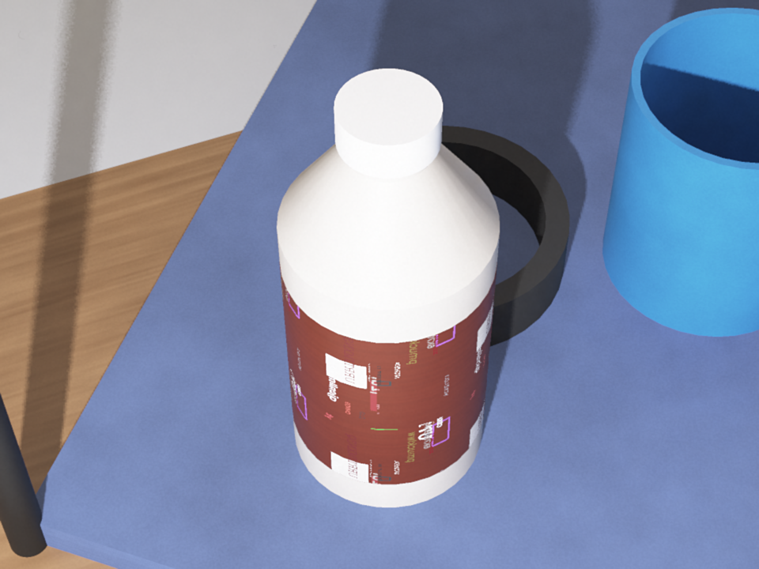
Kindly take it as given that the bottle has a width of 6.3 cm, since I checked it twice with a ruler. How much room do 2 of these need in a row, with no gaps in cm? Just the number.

12.6

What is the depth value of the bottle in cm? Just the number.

43.1

